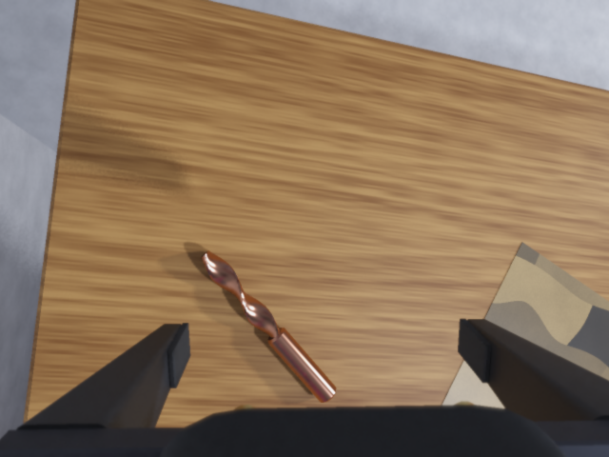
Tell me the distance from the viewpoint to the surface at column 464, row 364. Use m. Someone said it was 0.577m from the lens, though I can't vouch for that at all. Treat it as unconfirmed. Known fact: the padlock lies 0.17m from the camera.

0.245m

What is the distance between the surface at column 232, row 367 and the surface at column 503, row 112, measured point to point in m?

0.196m

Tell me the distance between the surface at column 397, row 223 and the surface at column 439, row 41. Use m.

0.923m

